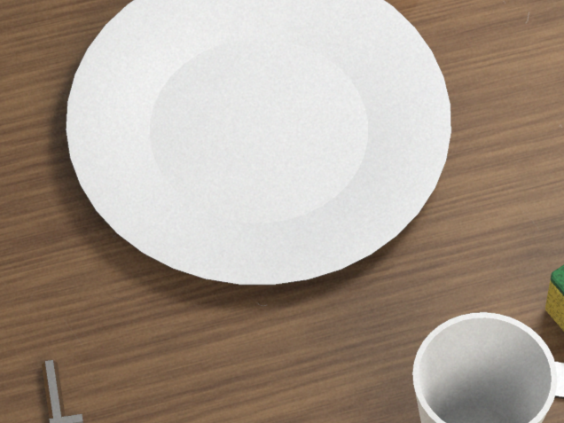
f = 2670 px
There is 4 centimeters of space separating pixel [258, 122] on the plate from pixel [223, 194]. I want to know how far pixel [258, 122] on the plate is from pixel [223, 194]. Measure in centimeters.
4 centimeters
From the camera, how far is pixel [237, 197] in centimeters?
around 116 centimeters
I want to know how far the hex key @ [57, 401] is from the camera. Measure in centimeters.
around 111 centimeters
